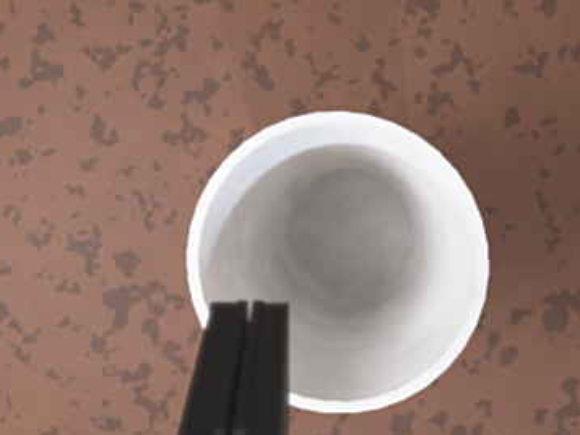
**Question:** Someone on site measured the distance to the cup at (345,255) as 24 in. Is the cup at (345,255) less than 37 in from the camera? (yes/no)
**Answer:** yes

